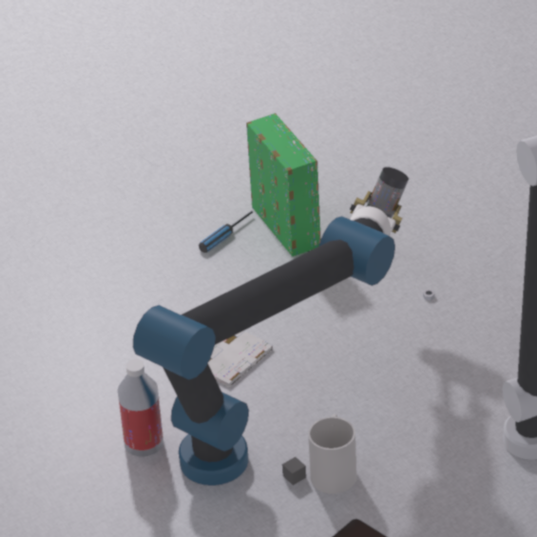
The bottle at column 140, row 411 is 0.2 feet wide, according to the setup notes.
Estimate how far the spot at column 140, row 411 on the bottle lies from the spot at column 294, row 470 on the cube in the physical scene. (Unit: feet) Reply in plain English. It comes to 0.8 feet.
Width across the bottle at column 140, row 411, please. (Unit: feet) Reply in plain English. The answer is 0.2 feet.
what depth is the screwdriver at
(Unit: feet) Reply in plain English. It's 13.1 feet away.
